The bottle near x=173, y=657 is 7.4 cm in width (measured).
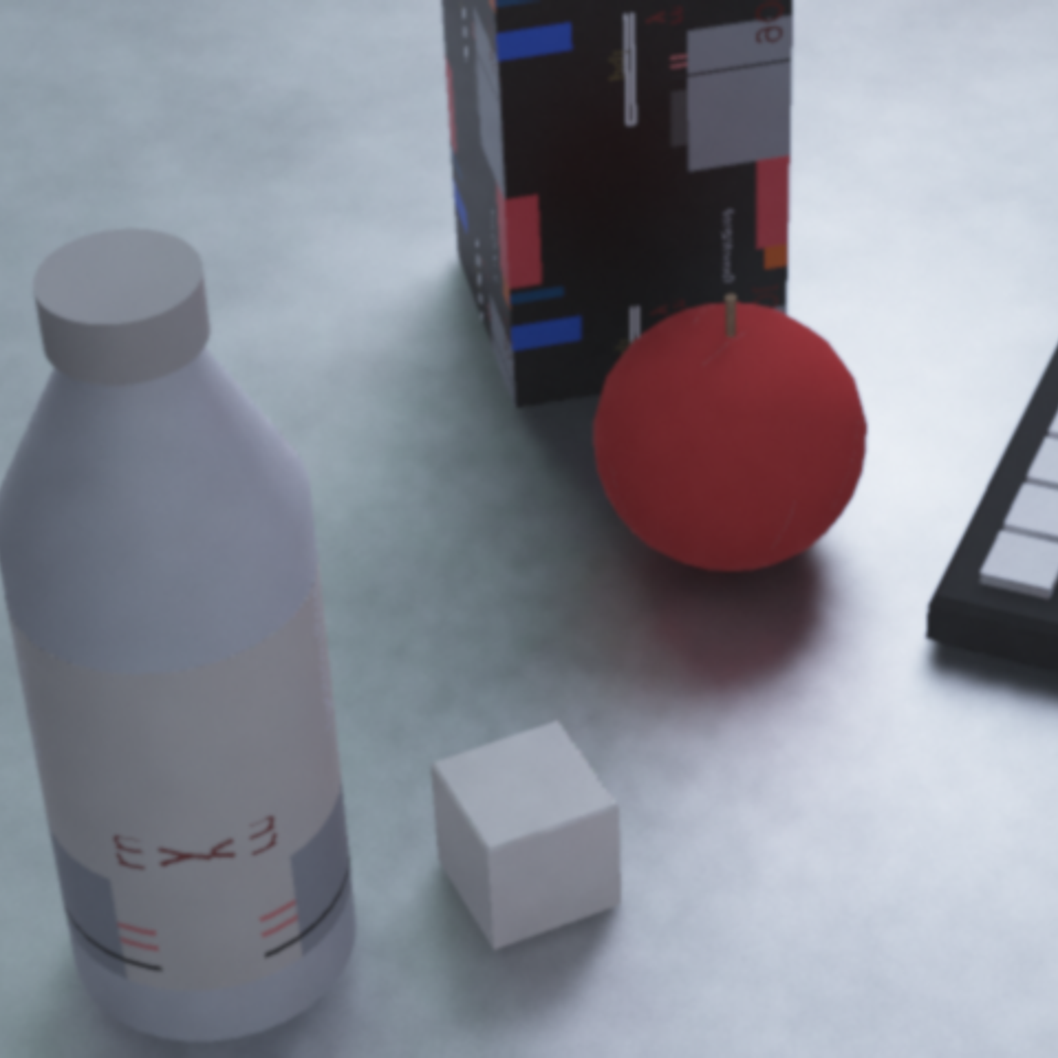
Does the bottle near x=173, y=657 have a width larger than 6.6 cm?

Yes

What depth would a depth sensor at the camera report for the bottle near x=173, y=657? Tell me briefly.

70.7 cm.

